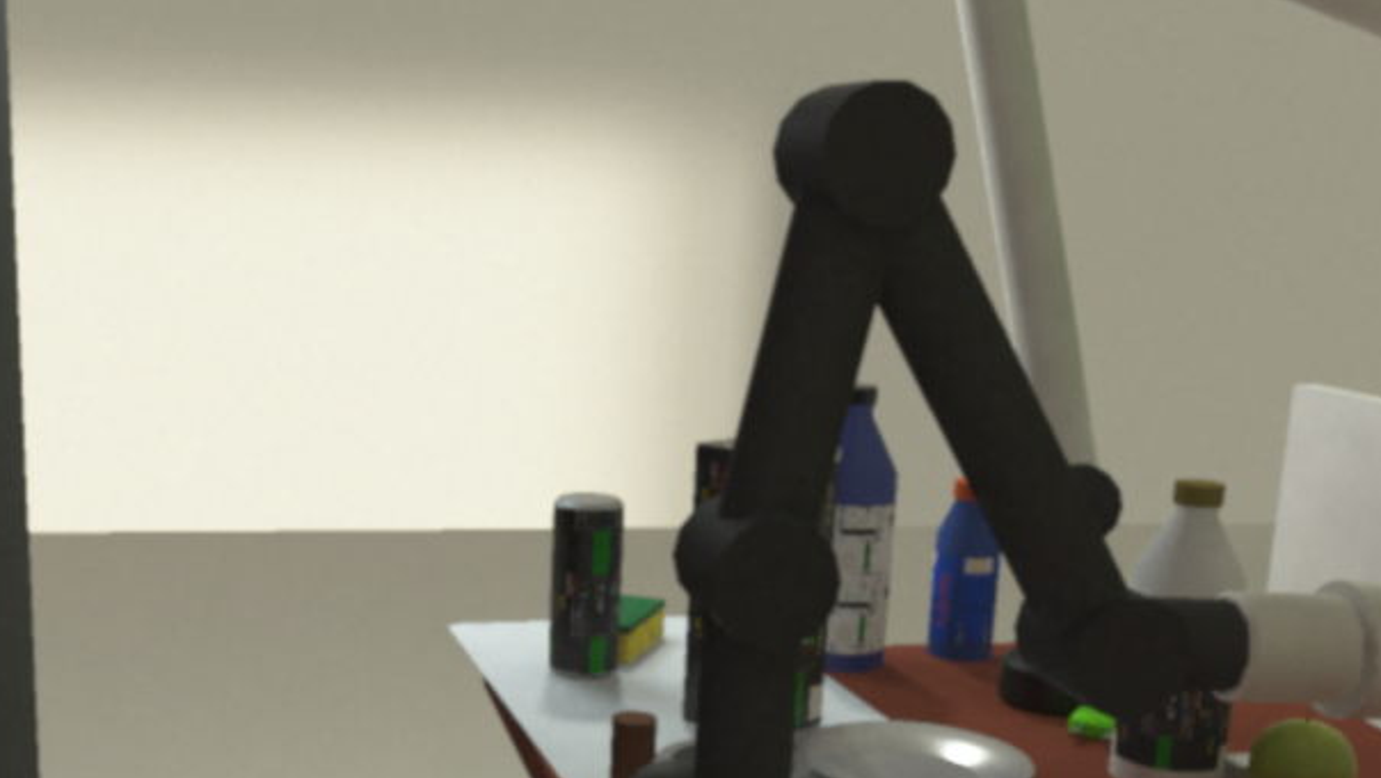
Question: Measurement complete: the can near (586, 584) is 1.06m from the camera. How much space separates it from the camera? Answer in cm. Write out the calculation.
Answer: Depth ≈ 106.0 cm (your figure)
No estimate is needed, so the answer is 106.0 cm.
